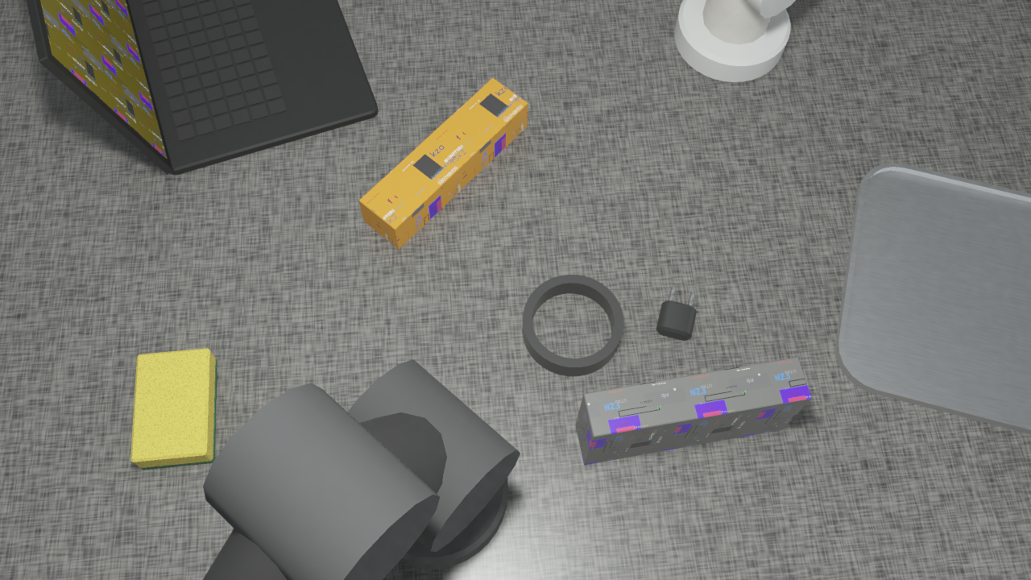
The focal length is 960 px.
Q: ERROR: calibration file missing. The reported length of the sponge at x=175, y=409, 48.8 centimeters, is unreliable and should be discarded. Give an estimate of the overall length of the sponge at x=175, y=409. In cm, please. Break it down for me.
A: Distance from the camera ≈ 84.5 cm
Endpoints: (172, 466), (175, 351)
Apparent size = √((175 - 172)² + (466 - 351)²) = 115 px
Physical size = distance from the camera × apparent size / focal length = 84.5 × 115 / 960 = 10.1 cm
